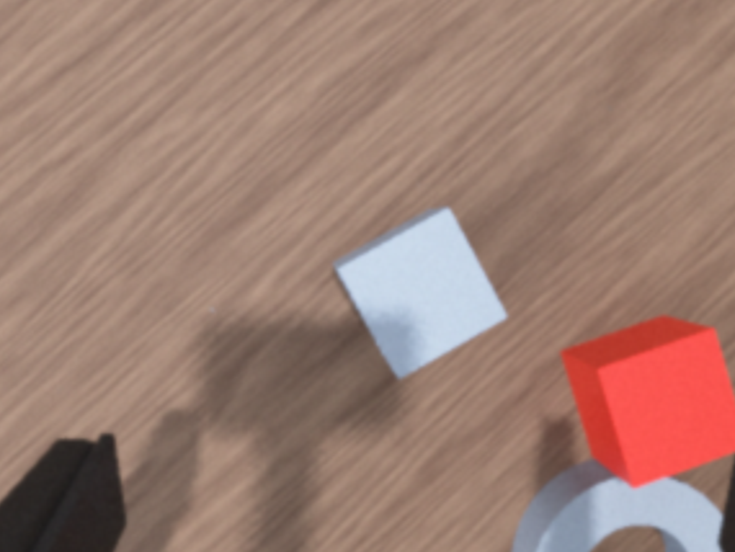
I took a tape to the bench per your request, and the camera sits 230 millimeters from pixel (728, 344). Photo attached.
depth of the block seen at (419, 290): 195 millimeters.
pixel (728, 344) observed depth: 230 millimeters.
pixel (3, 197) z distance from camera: 213 millimeters.
